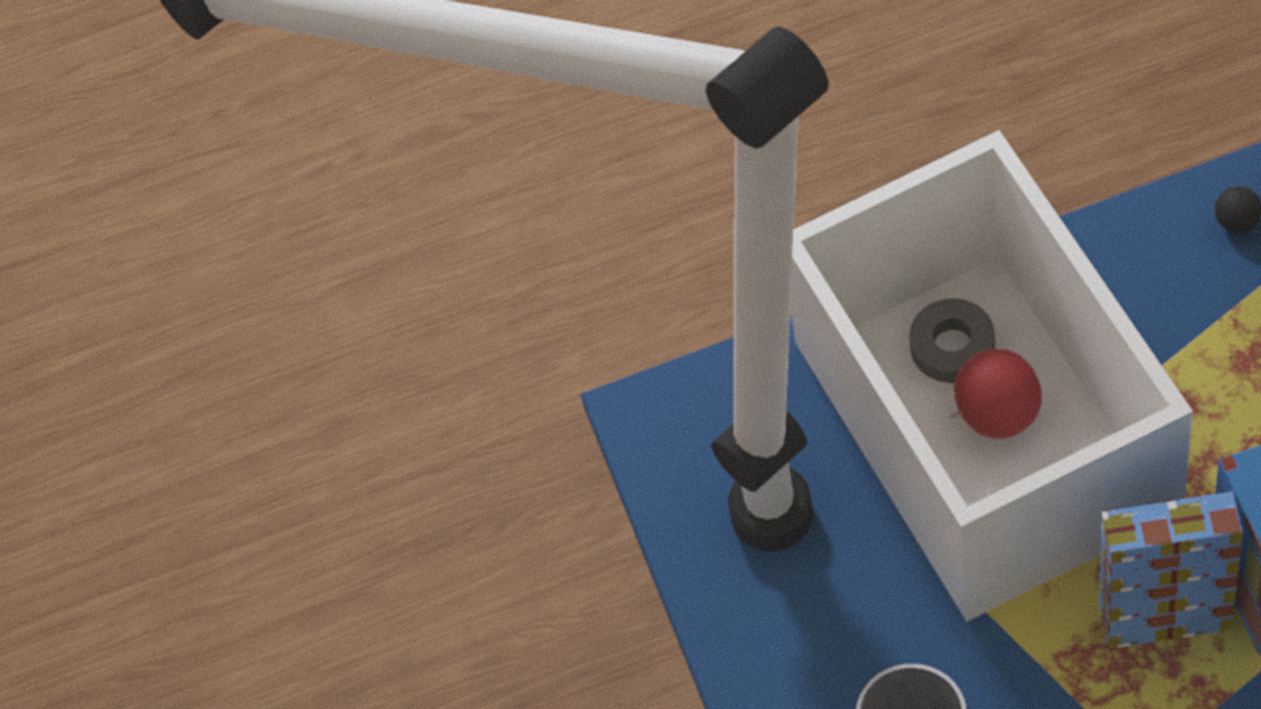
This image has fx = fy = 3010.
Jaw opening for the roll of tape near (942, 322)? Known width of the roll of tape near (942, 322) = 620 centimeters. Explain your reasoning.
620 centimeters can't be right, so I'll go by the picture.
Distance ~ 252.6 cm
Edge pixels: (917, 364), (981, 308)
Size in pixels = sqrt((981 - 917)**2 + (364 - 308)**2) = 85 px
Actual size = distance * size in pixels / focal length = 252.6 * 85 / 3010 = 7.1 cm
